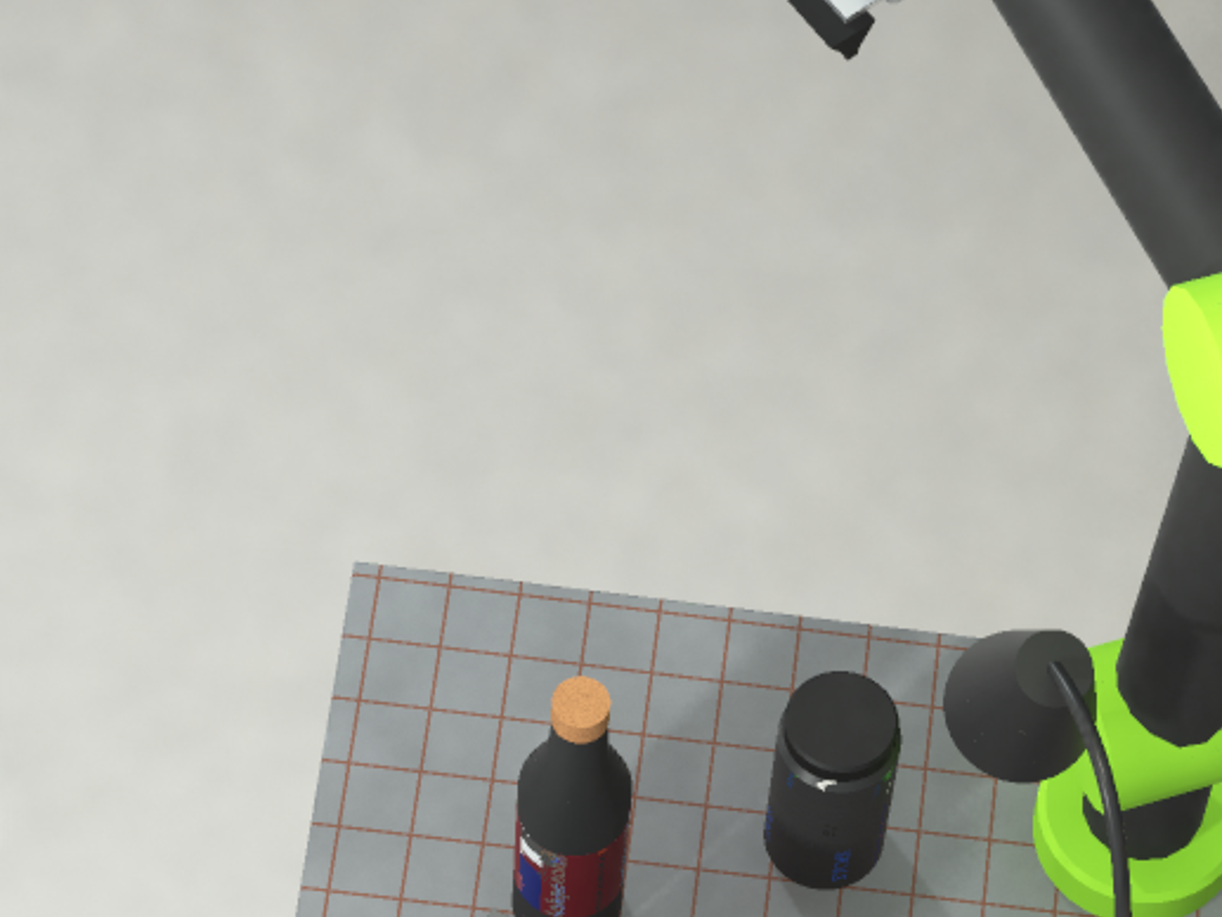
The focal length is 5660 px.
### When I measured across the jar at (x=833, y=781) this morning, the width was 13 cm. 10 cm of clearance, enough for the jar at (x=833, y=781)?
no

